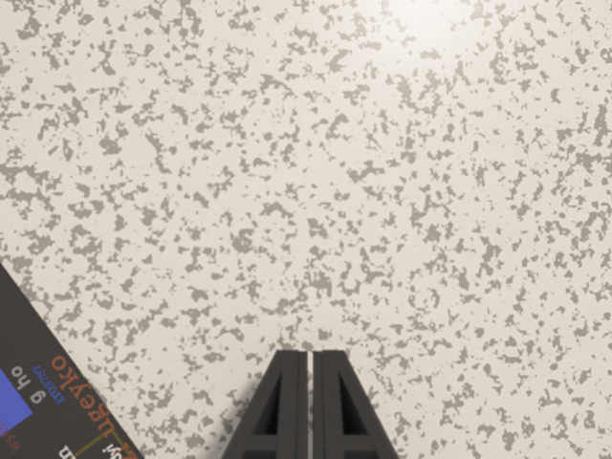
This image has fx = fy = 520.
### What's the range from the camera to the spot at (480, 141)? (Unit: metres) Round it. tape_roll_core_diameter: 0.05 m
0.13 m

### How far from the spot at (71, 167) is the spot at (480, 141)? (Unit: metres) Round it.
0.09 m

